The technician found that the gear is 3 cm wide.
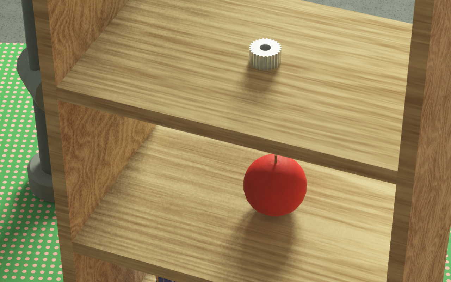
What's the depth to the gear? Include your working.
Physical size: about 3.0 cm (given)
Edges: (249, 54), (280, 54)
Size in pixels = 280 - 249 = 31 px
Focal length: about 1330 px
Depth = focal length * physical size / size in pixels = 1330 * 3.0 / 31 = 128.7 cm
